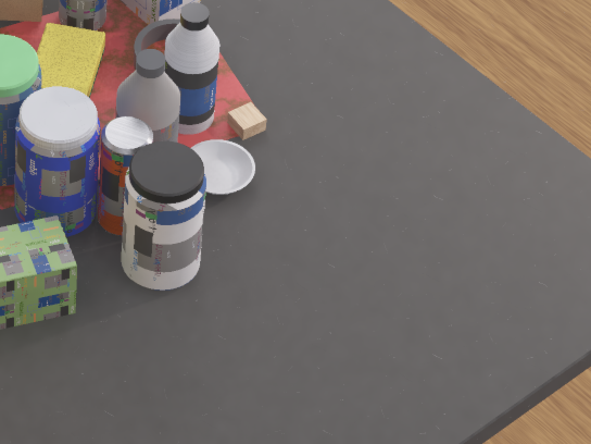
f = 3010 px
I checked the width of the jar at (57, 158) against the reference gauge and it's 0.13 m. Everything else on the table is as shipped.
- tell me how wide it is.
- 0.13 m
